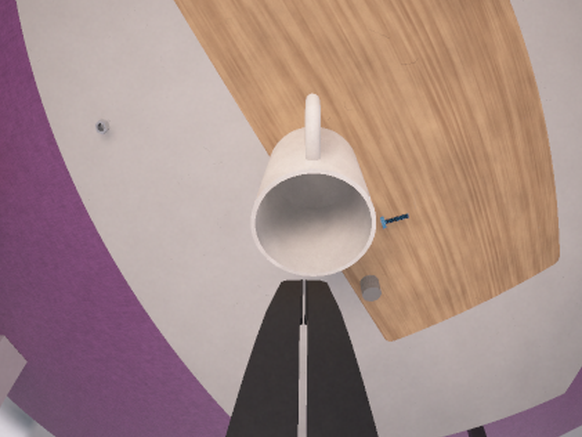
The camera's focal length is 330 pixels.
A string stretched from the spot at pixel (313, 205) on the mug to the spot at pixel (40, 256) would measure 1633 mm.
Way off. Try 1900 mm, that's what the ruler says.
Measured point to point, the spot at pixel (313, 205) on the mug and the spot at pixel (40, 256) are 1900 mm apart.
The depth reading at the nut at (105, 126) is 323 mm.
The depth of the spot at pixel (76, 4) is 258 mm.
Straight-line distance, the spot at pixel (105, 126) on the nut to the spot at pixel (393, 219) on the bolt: 344 mm.
